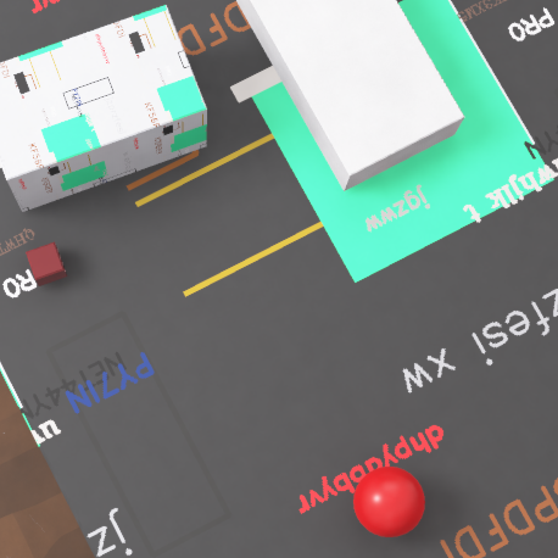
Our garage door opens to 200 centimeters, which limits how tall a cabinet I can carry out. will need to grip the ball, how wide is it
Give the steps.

Depth ≈ 75.2 cm
Opposite edges: (353, 501), (424, 501)
Size in the image = 424 - 353 = 71 px
Focal length ≈ 1260 px
Physical size = depth · size in the image / focal length = 75.2 · 71 / 1260 = 4.2 cm
